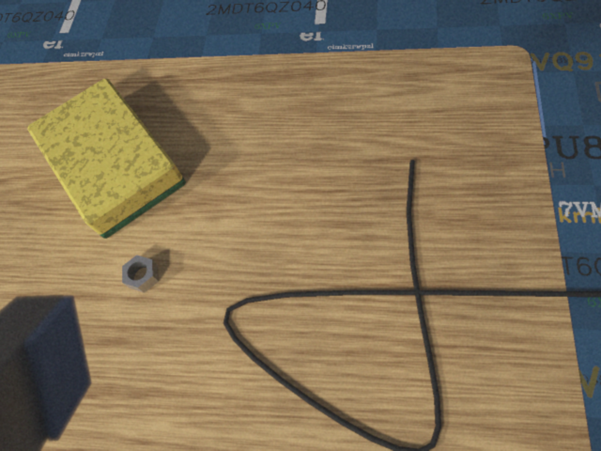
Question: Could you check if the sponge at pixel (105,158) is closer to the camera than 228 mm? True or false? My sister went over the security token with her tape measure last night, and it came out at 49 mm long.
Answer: false

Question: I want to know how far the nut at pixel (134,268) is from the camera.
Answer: 323 mm

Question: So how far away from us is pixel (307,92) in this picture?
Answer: 372 mm

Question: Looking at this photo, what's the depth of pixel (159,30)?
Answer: 422 mm

